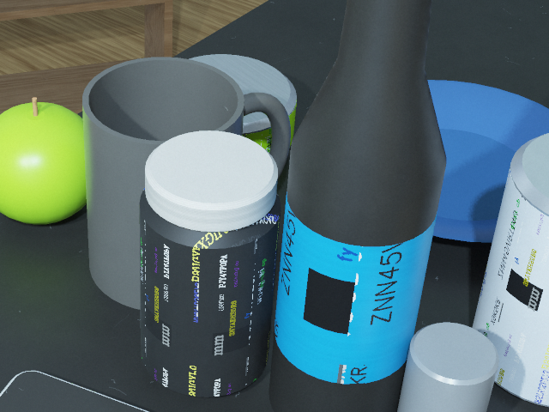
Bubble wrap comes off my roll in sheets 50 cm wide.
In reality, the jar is 5.8 cm wide.
